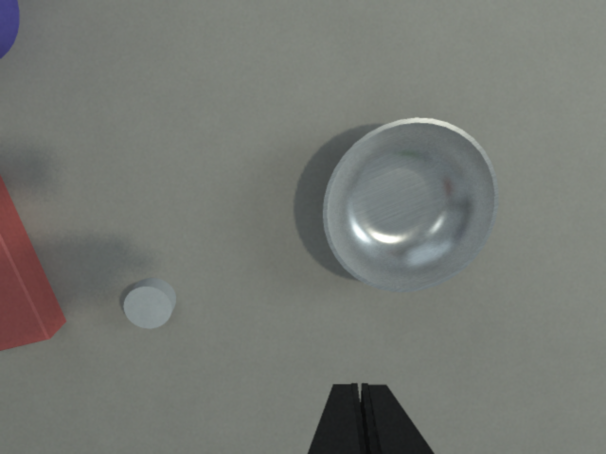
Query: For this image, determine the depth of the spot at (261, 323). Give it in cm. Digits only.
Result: 34.7
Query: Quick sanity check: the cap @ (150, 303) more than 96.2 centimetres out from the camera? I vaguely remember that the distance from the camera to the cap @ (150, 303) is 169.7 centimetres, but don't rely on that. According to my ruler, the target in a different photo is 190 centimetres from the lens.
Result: no
